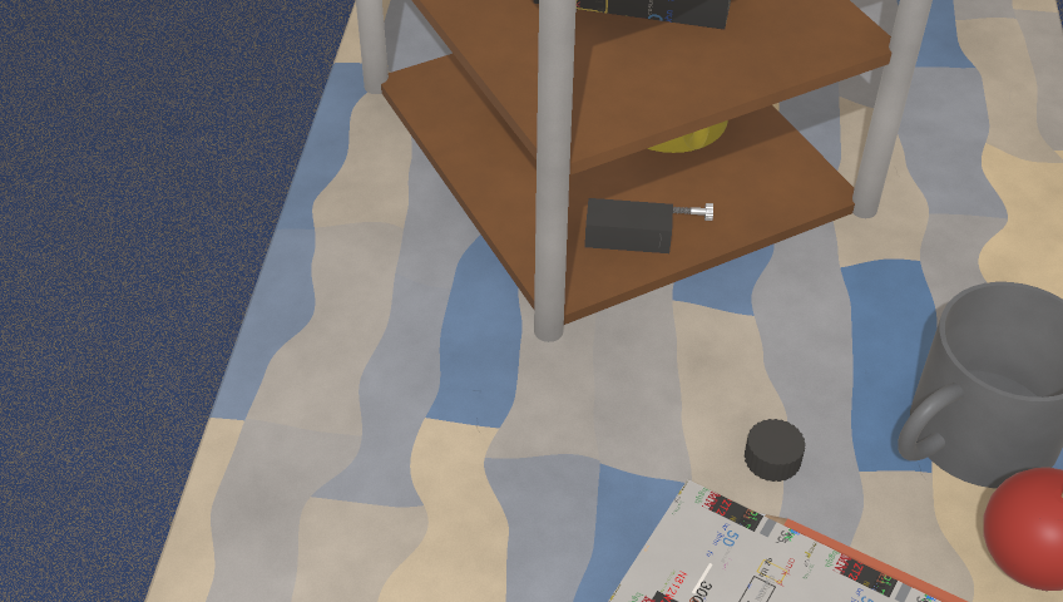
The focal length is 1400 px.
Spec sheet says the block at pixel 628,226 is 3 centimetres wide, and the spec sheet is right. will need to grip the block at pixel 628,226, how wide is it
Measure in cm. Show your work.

True size ≈ 3.0 cm (as stated)
Answer: 3.0 cm
